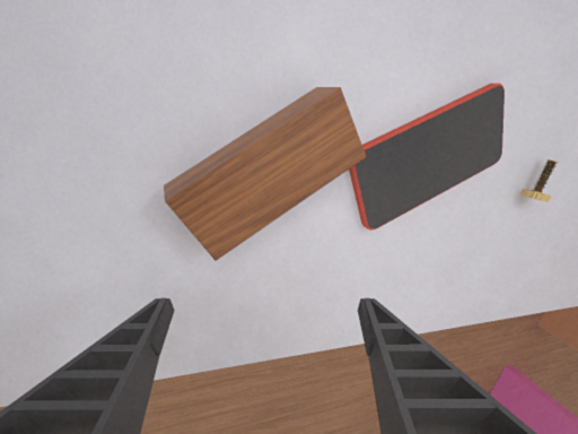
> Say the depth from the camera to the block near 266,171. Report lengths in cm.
17.1
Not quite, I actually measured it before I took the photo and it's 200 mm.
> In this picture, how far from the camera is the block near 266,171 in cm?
20
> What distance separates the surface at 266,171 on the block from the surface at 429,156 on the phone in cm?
17.1
